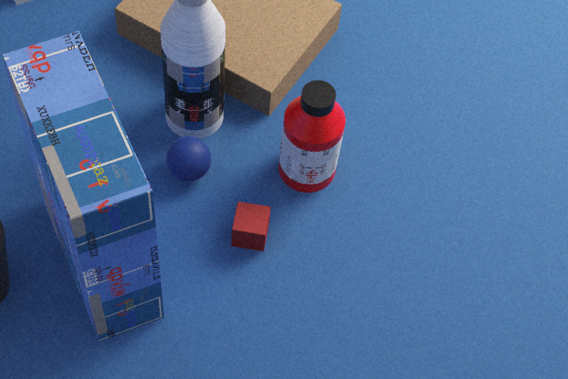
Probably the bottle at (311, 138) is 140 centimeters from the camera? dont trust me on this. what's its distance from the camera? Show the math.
Actual size ≈ 5.4 cm
Edge pixels: (282, 132), (341, 140)
Size in the image = √((341 − 282)² + (140 − 132)²) = 60 px
Focal length ≈ 1010 px
Depth = focal length × actual size ÷ size in the image = 1010 × 5.4 ÷ 60 = 90.9 cm
